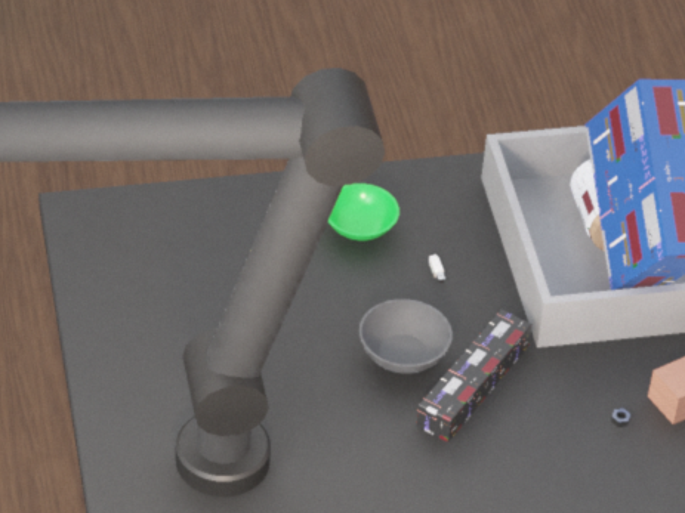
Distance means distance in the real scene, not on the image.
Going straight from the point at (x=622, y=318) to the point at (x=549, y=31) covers 1.94 m.
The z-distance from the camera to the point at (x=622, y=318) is 3.15 m.
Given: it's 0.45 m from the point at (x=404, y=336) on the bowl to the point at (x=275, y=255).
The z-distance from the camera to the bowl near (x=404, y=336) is 3.17 m.
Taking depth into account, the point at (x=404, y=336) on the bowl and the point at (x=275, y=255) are 0.45 m apart.
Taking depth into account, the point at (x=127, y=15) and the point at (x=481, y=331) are 2.05 m apart.
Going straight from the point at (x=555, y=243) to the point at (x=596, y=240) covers 0.06 m.
